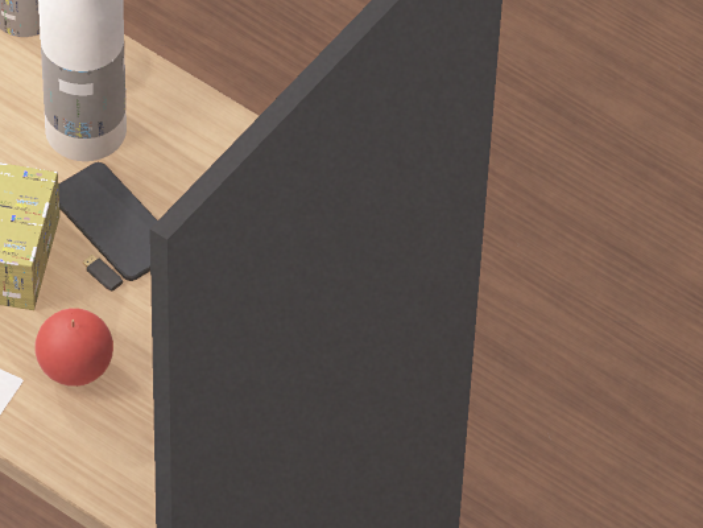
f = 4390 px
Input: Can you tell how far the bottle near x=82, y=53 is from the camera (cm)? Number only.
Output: 457
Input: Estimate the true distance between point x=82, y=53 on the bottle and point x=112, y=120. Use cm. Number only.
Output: 13
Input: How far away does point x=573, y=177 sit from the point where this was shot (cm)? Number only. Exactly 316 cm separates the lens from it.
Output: 316
